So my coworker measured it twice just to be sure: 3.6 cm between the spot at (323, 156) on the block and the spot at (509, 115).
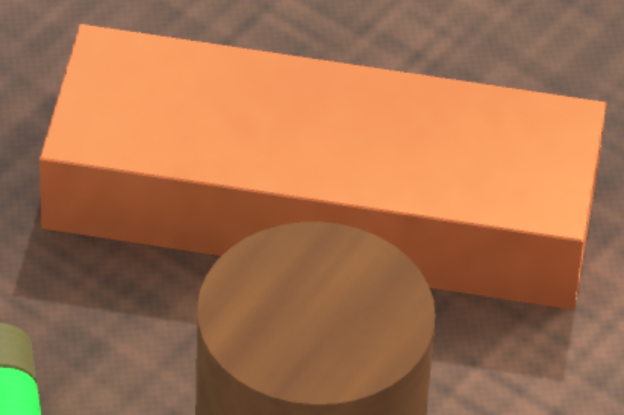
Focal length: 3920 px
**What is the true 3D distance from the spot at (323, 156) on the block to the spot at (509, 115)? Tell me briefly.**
3.6 cm

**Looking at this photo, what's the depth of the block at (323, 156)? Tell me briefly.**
That's 71 cm.

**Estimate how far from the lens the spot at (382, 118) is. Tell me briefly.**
71.7 cm from the camera.

